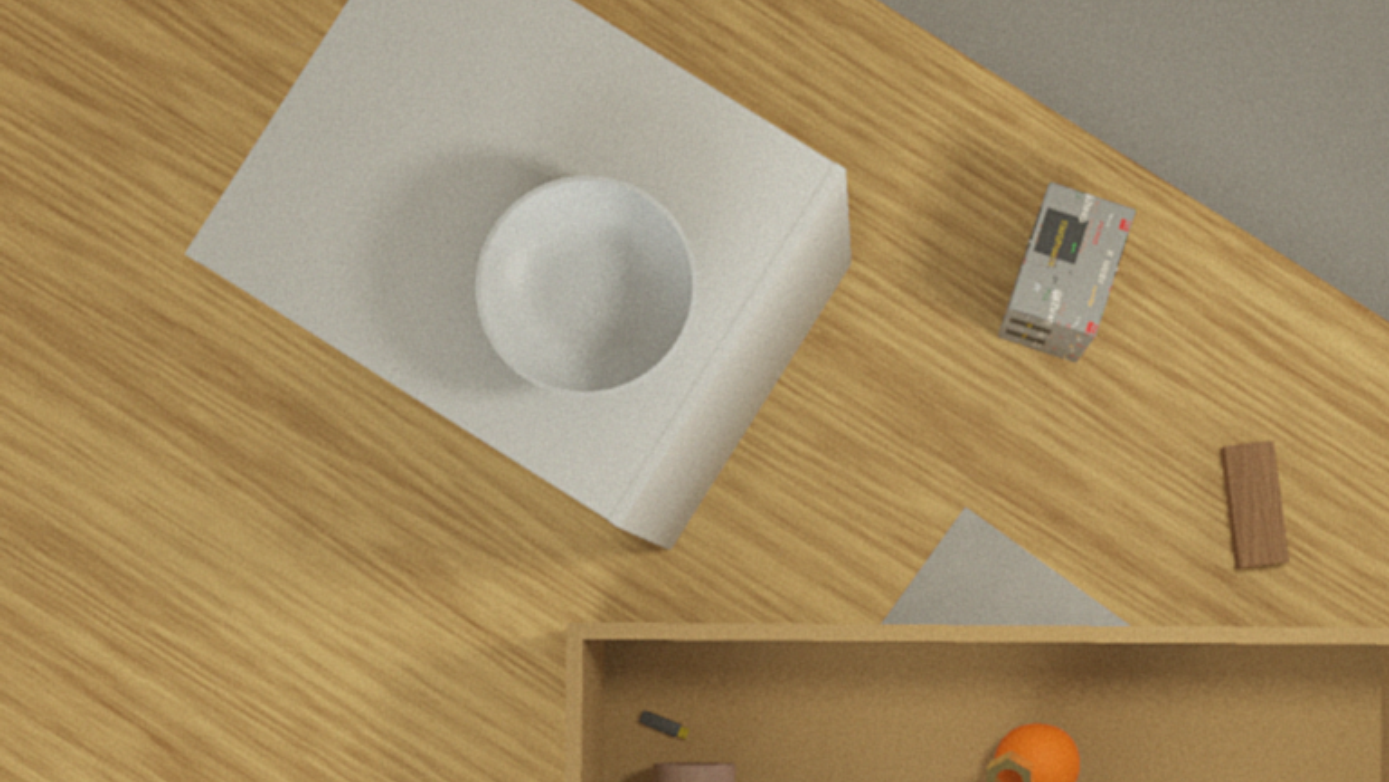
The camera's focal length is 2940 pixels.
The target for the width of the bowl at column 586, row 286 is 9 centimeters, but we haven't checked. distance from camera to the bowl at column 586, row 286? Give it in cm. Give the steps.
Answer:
Physical size ≈ 13.1 cm
Edge pixels: (476, 286), (697, 286)
Apparent size = 697 - 476 = 221 px
Depth = focal length × physical size / apparent size = 2940 × 13.1 / 221 = 174.3 cm
